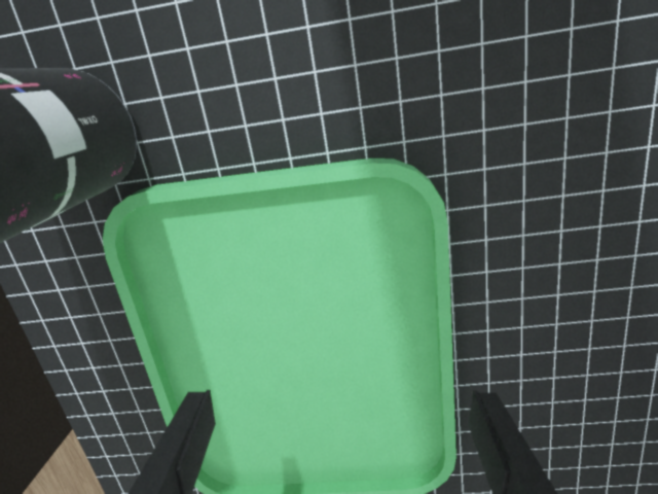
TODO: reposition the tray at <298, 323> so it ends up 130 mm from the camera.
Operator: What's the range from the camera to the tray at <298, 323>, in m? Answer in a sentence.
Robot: It's roughly 0.223 meters from the lens.
